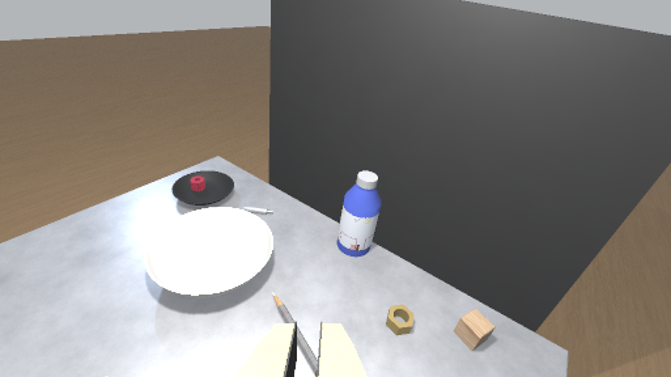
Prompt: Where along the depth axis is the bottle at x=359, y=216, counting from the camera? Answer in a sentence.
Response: The camera sees the bottle at x=359, y=216 at a depth of 476 millimeters.

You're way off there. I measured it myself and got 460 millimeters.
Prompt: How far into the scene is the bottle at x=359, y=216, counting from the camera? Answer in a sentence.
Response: In camera coordinates, the bottle at x=359, y=216 has a depth of 460 millimeters.

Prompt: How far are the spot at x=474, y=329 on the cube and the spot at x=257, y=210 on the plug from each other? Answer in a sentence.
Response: A straight line from the spot at x=474, y=329 on the cube to the spot at x=257, y=210 on the plug would be 369 millimeters long.

